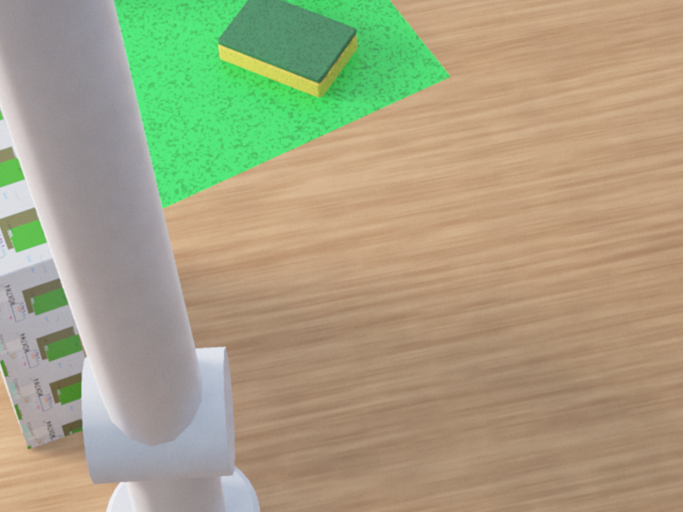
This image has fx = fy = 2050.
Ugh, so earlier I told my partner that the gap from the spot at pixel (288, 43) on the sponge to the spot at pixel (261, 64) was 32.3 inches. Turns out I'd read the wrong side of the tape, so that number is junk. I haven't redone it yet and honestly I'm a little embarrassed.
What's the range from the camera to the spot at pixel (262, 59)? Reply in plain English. It's about 66.3 inches away.
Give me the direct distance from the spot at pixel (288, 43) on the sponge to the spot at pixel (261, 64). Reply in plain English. Estimated: 1.1 inches.
